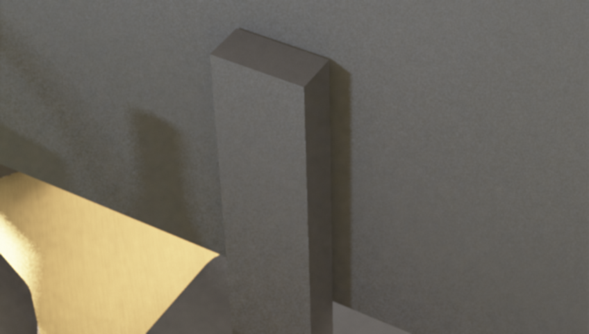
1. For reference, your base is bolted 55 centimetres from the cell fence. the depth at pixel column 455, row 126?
roughly 73.9 centimetres
